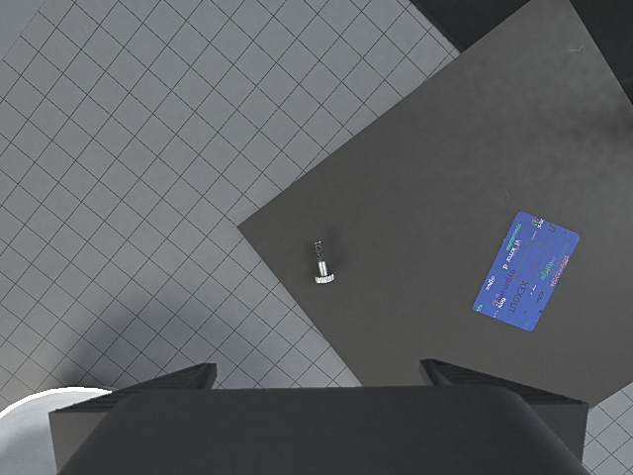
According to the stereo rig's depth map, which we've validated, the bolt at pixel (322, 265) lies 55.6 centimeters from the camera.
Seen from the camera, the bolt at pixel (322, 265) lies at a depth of 55.6 centimeters.
